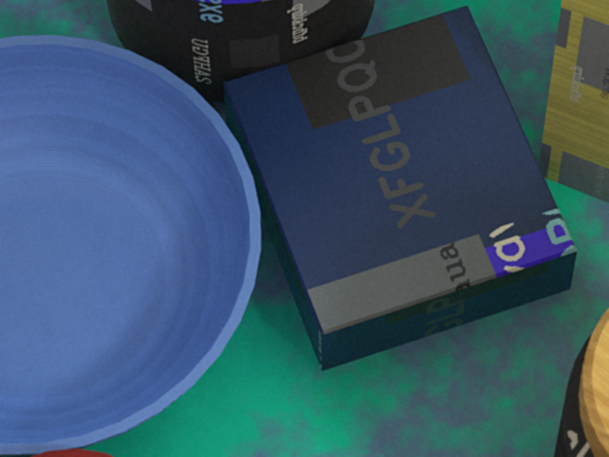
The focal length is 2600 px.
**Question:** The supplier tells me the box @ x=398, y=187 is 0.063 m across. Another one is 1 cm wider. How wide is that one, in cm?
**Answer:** 7.3

